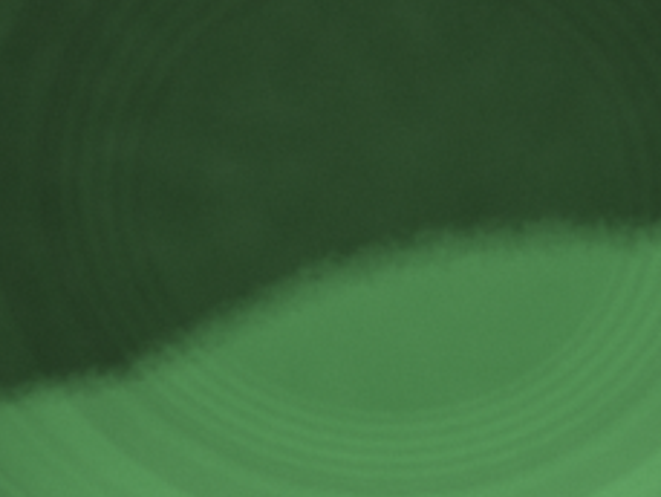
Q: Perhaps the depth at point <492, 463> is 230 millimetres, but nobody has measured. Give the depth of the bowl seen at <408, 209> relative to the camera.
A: about 180 millimetres
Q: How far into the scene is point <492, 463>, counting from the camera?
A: about 200 millimetres
